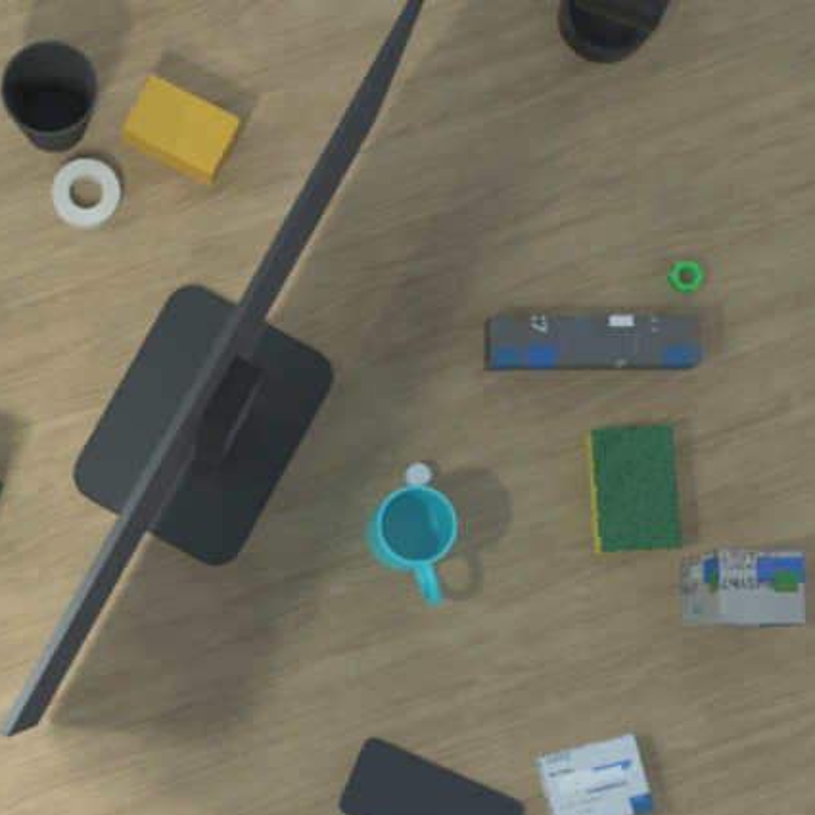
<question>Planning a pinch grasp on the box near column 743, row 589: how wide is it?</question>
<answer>0.06 m</answer>
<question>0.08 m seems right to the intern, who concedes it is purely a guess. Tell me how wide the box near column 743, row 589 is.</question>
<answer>0.06 m</answer>
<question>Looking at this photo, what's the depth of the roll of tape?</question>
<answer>1.91 m</answer>
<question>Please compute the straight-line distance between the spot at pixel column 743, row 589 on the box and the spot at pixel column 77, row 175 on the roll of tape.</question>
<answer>0.69 m</answer>
